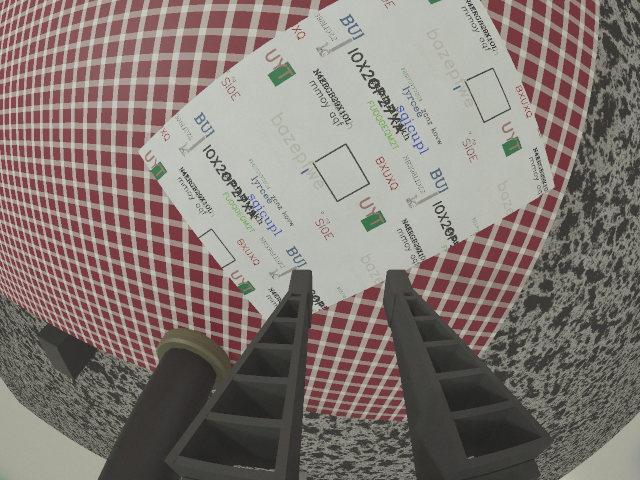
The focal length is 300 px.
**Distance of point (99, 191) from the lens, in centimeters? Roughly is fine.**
23 centimetres

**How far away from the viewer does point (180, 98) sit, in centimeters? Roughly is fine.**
19 centimetres

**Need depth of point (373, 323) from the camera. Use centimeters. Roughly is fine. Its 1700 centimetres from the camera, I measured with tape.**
It looks closer to 27 centimetres, so I'd double-check that 1700 centimetres.

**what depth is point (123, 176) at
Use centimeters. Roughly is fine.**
22 centimetres

